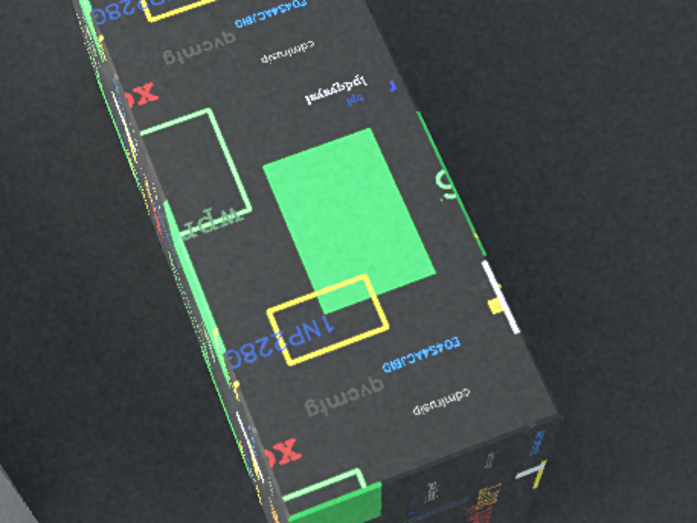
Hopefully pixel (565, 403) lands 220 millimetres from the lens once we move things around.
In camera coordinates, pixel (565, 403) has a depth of 444 millimetres.
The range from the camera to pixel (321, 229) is 360 millimetres.
